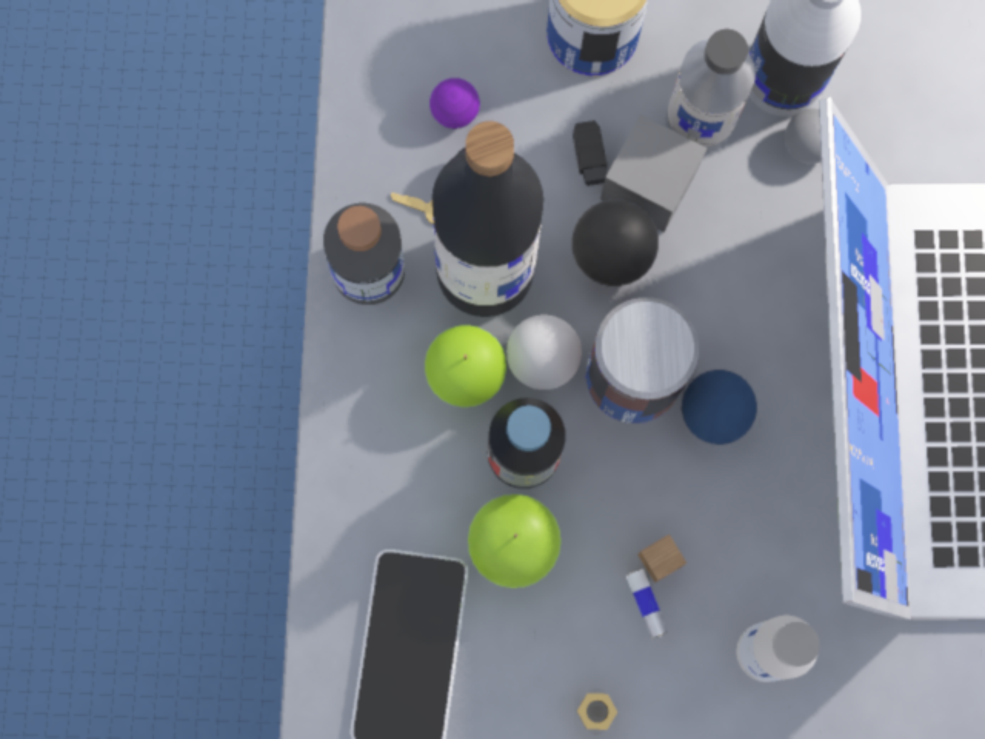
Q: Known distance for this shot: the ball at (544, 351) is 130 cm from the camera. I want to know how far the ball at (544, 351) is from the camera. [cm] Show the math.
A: Distance ~ 130.0 cm (from the question)
Answer: 130.0 cm
